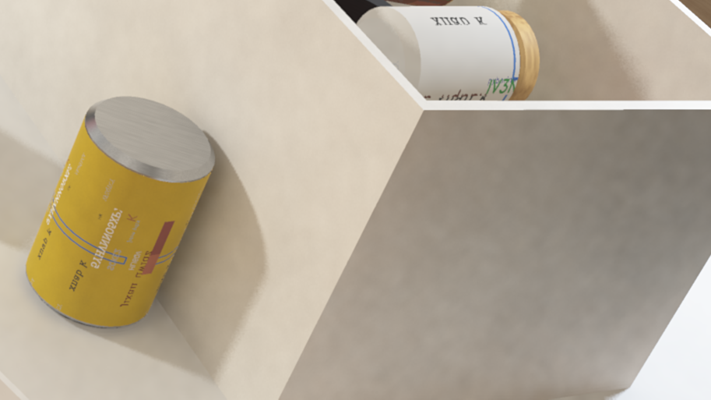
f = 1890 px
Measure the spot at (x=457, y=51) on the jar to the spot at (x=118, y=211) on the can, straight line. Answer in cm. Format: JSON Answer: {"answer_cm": 20}
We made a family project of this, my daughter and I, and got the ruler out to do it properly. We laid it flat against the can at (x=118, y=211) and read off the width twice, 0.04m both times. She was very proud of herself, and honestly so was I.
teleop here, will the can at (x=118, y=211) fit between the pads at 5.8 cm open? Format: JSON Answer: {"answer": true}
